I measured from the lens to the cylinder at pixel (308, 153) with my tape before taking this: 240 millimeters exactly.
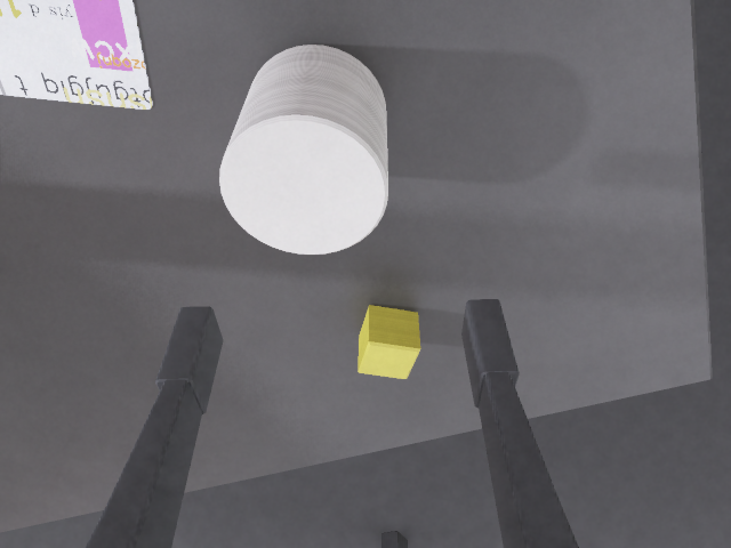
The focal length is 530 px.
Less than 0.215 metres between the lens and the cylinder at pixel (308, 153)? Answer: No.
